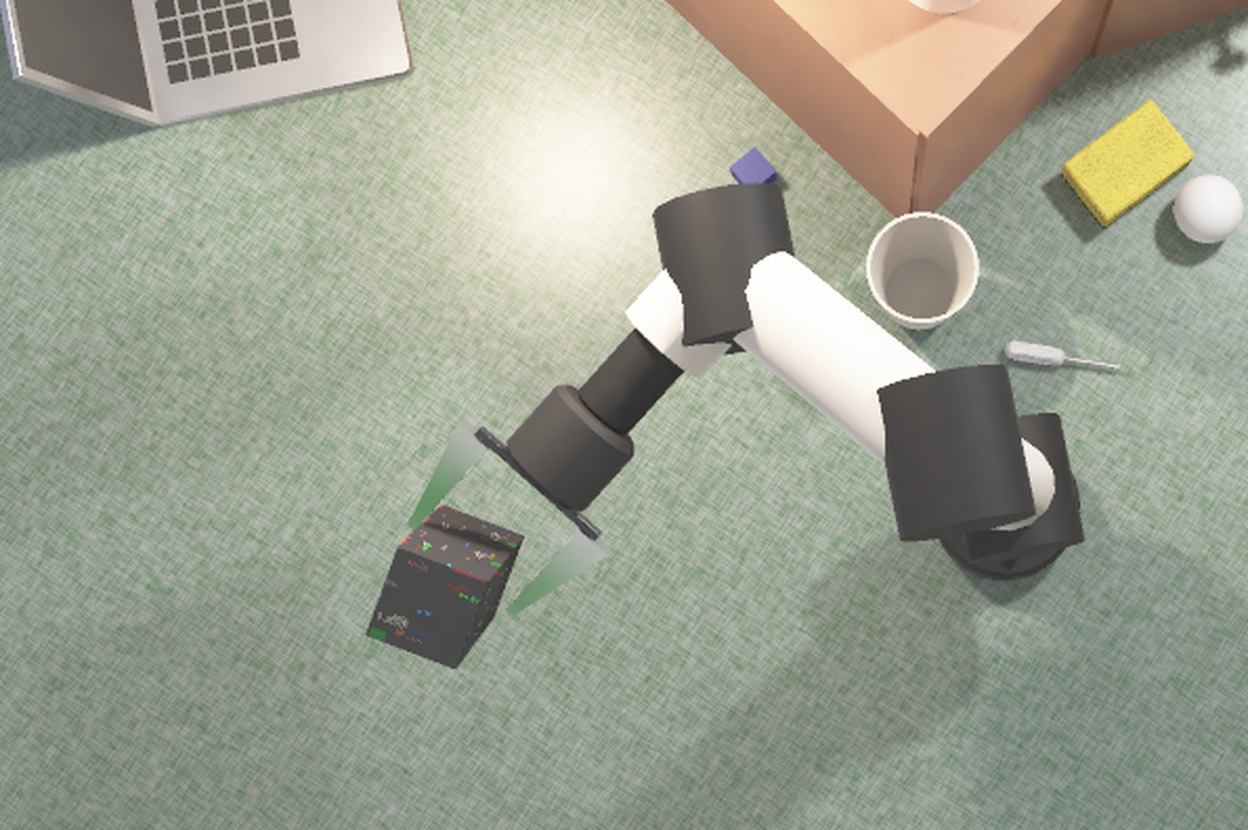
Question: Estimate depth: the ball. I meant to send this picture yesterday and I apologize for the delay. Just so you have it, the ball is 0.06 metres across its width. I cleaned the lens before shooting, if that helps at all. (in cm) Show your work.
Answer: True span = 6.0 cm (as stated)
Opposite edges: (1184, 232), (1232, 184)
Span in pixels = √((1232 − 1184)² + (232 − 184)²) = 68 px
Focal length ≈ 2630 px
Depth = focal length × true span ÷ span in pixels = 2630 × 6.0 ÷ 68 = 232.1 cm
